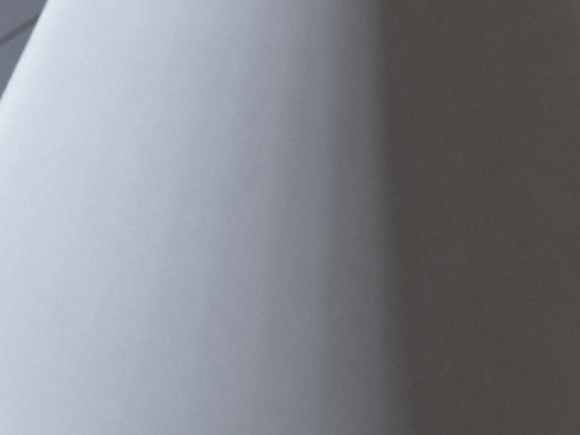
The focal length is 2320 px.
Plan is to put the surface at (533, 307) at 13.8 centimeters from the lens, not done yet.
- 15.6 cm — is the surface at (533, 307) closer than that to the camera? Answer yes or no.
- no
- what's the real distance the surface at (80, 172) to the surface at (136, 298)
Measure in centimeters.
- 1.2 cm
